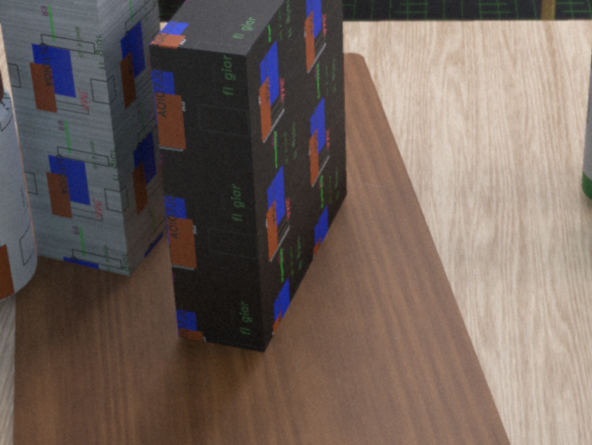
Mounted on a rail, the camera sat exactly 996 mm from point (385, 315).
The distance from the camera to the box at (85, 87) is 963 mm.
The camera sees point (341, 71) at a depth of 1048 mm.
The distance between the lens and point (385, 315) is 996 mm.
